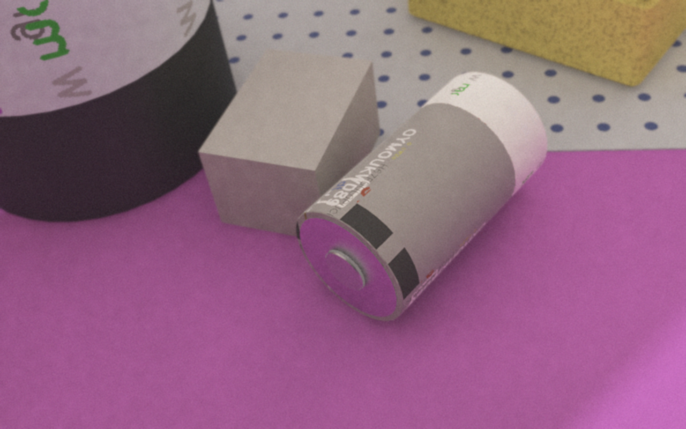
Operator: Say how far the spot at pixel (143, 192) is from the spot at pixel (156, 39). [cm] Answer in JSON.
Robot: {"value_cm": 4.6}
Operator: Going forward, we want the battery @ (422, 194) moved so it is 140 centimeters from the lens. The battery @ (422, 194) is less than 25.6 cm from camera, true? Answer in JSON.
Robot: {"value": true}
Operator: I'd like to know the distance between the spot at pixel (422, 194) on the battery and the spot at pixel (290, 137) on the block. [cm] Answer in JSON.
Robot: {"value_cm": 4.3}
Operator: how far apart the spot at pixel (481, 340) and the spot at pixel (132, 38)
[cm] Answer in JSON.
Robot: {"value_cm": 11.4}
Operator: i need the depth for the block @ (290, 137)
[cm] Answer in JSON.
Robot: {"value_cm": 21.1}
